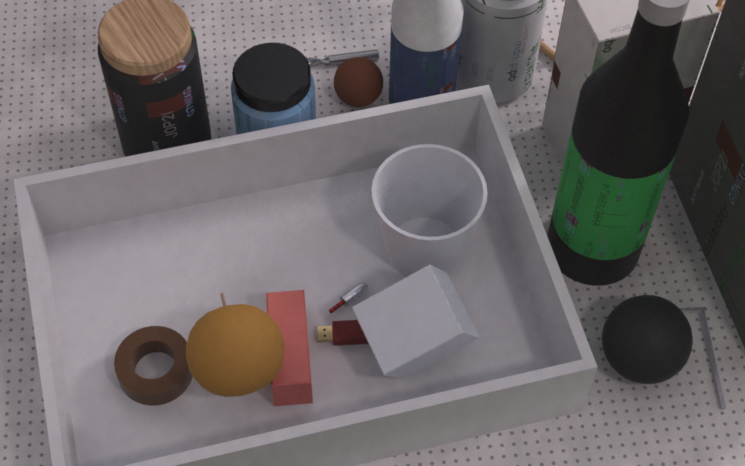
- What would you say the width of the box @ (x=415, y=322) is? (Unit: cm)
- Roughly 7.6cm
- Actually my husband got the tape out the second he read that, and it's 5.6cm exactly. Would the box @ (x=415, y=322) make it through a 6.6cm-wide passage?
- Yes
